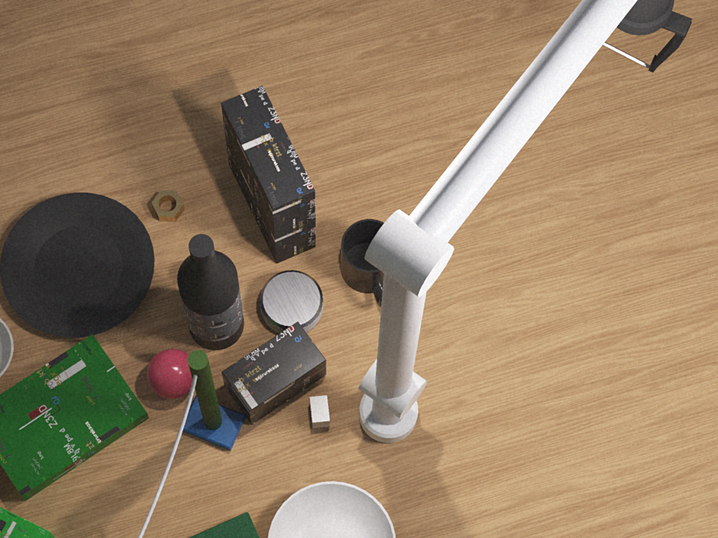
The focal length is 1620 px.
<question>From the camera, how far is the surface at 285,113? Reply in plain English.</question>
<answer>The distance between the lens and the surface at 285,113 is 2.31 m.</answer>
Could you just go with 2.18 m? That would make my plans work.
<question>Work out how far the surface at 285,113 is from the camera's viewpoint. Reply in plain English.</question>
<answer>The camera sees the surface at 285,113 at a depth of 2.31 m.</answer>
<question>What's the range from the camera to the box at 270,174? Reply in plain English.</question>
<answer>The box at 270,174 sits 2.05 m from the camera.</answer>
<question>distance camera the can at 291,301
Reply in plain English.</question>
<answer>The z-distance from the camera to the can at 291,301 is 2.17 m.</answer>
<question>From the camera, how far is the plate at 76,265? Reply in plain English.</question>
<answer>The distance from the camera to the plate at 76,265 is 2.22 m.</answer>
